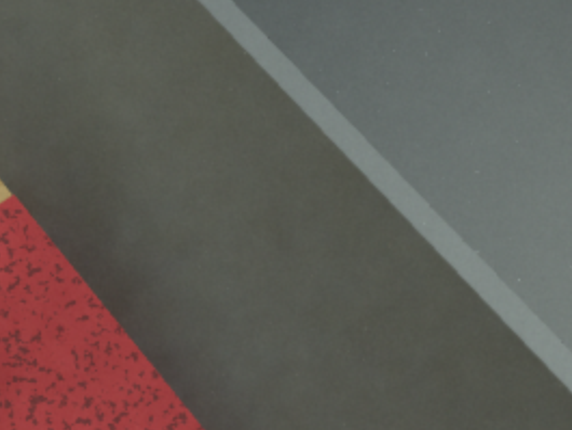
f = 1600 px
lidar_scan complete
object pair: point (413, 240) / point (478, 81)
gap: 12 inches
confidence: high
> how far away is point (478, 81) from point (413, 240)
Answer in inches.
12 inches
